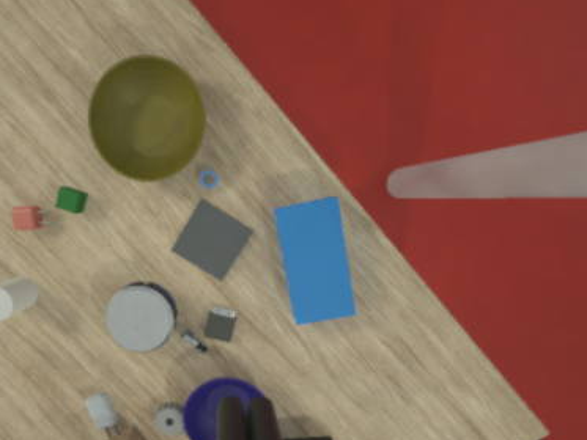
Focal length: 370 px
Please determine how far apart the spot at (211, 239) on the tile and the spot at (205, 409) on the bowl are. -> 8.9 inches
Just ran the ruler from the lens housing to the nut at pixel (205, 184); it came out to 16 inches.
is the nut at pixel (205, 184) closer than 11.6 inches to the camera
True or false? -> false
